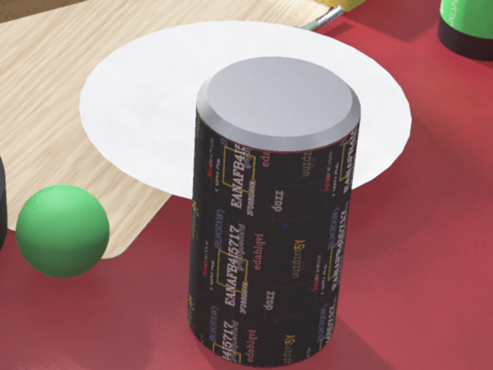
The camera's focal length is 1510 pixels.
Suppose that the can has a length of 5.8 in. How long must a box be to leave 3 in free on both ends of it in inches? Going by the figure you gave, it's 11.8 in.
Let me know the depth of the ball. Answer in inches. The camera is 29.1 in from the ball.
